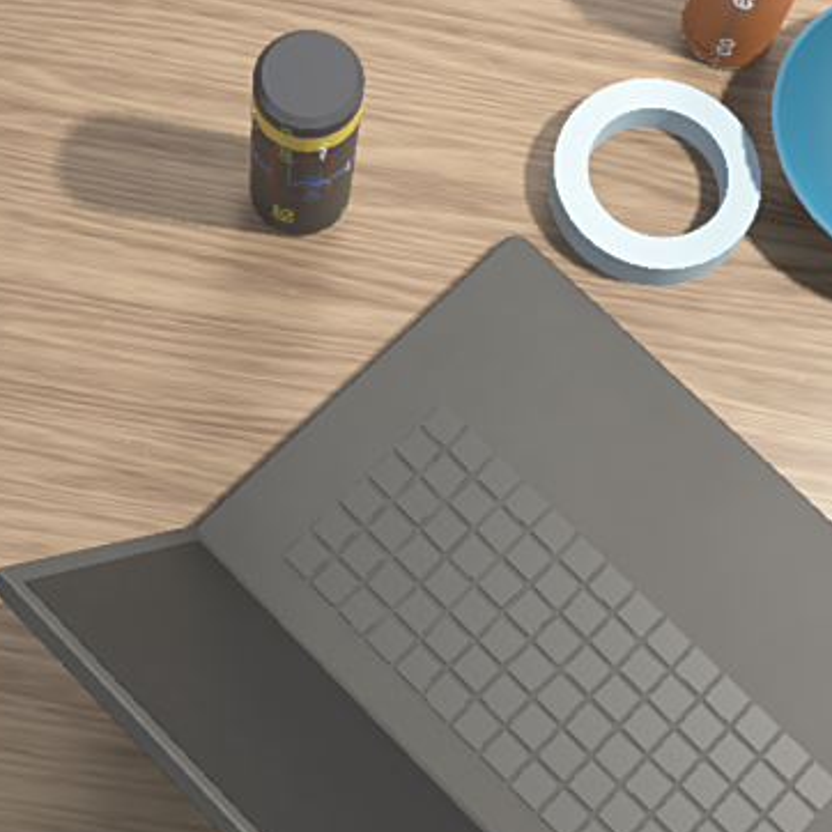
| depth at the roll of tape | 114 cm |
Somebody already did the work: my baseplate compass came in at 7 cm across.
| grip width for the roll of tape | 11 cm |
